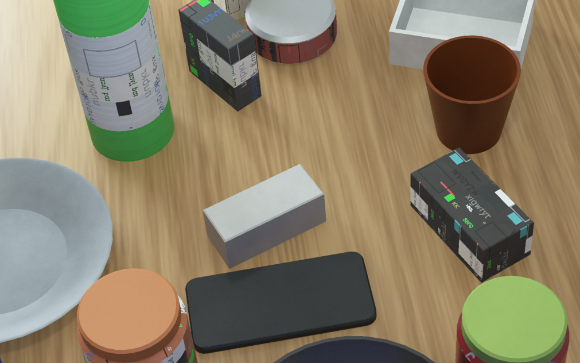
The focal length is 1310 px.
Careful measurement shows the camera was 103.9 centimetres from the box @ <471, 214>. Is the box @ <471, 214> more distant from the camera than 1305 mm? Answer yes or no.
No.

